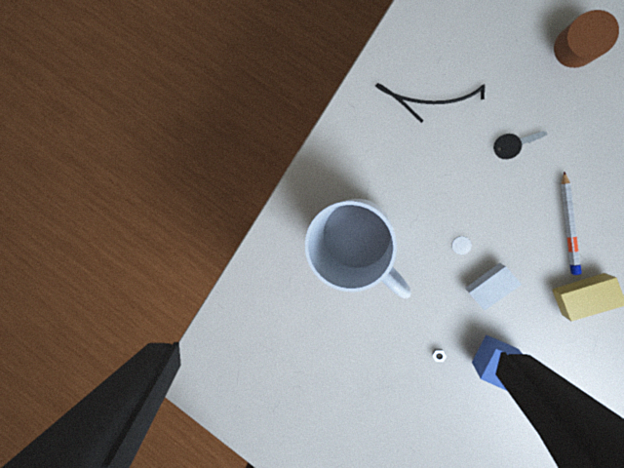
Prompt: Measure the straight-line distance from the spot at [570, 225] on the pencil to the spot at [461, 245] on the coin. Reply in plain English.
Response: Roughly 10.5 cm in a straight line.

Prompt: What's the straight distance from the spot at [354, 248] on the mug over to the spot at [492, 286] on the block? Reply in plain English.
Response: I get 15 cm.

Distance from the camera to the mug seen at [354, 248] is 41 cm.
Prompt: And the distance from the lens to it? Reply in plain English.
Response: From what you told me, 41 cm.

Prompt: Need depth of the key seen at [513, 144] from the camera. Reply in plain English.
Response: It's 36.6 cm away.

